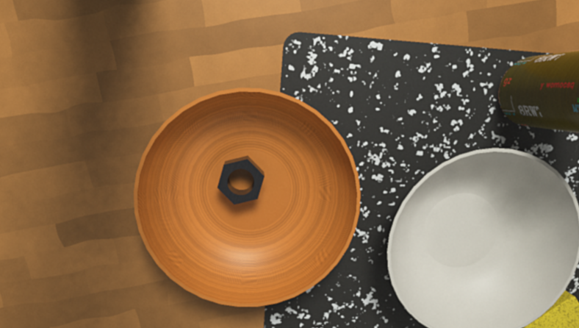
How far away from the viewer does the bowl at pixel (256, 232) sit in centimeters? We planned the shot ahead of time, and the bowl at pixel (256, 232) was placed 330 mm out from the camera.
33 centimetres
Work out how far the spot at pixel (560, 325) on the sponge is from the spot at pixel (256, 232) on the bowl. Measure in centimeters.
around 26.4 centimetres
